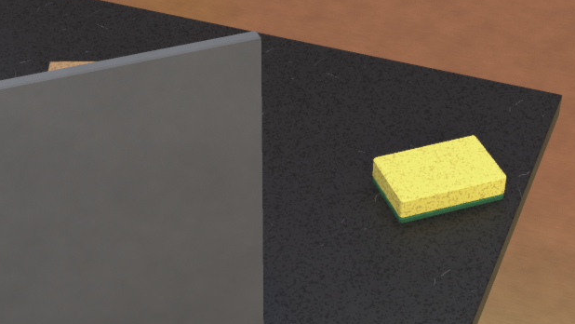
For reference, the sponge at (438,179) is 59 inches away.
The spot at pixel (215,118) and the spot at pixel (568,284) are 66.1 inches apart.
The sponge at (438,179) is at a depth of 59 inches.
